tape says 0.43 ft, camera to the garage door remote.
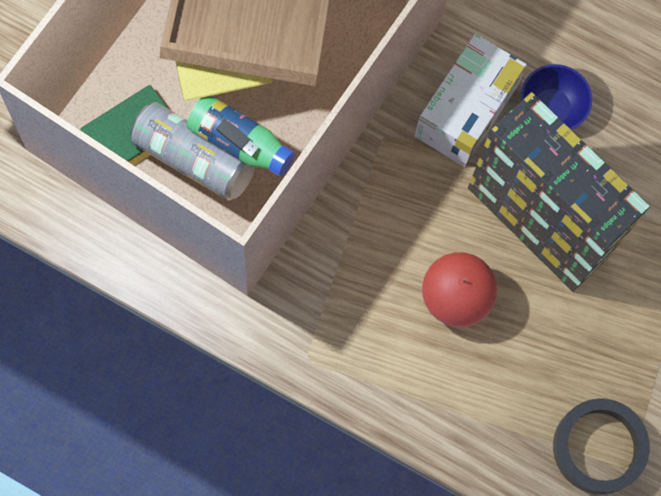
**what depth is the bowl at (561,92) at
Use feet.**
It's about 6.1 ft away.

